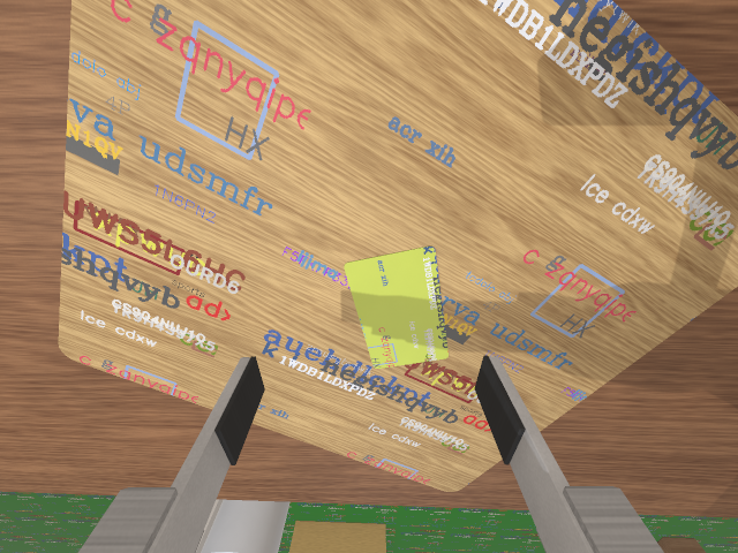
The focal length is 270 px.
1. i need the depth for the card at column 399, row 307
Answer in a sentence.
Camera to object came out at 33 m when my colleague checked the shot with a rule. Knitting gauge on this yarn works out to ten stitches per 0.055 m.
33 m can't be right. It looks like about 0.173 m.
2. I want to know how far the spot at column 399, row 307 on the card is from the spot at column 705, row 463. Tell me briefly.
About 0.321 m apart.
